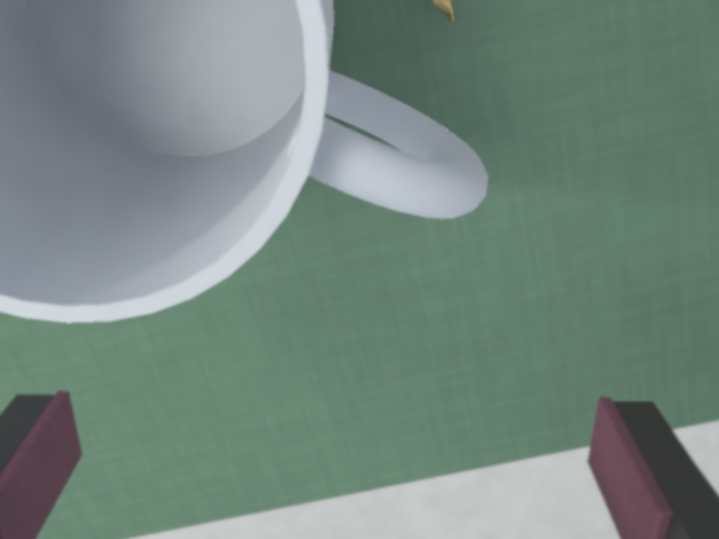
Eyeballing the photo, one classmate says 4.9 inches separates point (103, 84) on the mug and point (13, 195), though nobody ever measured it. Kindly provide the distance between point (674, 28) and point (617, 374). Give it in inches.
4.2 inches

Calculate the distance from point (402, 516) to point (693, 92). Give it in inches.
54.9 inches

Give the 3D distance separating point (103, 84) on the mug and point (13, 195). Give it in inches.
2.2 inches

